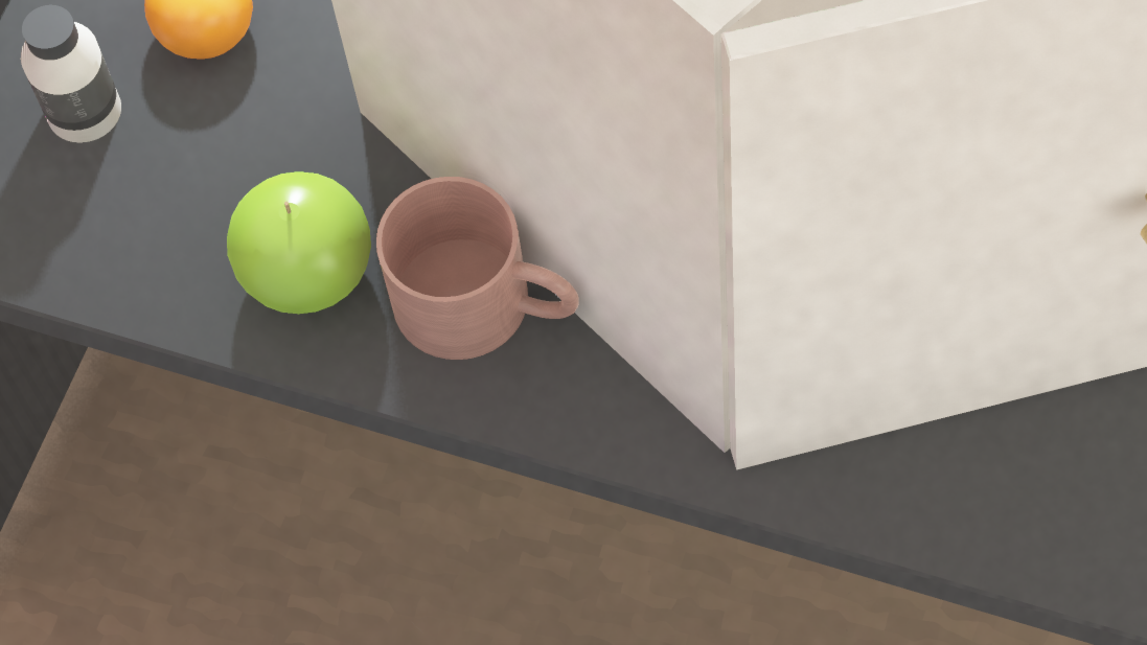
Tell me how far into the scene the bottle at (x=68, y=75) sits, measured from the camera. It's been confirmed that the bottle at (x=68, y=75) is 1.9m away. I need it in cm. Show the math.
Distance from the camera: about 190.0 cm (from the question)
So the depth is 190.0 cm.
